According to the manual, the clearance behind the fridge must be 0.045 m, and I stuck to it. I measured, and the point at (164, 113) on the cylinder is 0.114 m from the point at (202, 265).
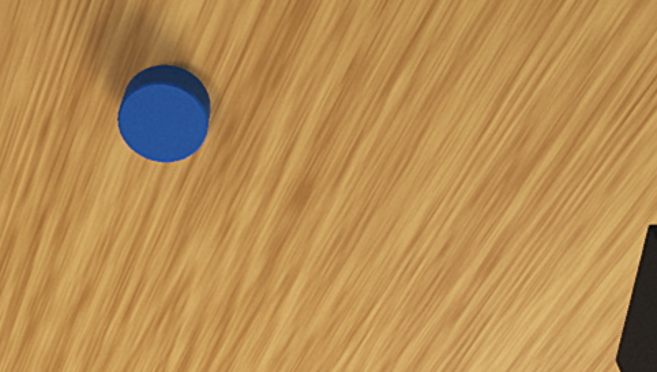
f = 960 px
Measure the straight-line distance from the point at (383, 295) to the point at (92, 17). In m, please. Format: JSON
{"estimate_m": 0.237}

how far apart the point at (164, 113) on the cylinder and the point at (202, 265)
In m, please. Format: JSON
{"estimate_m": 0.114}

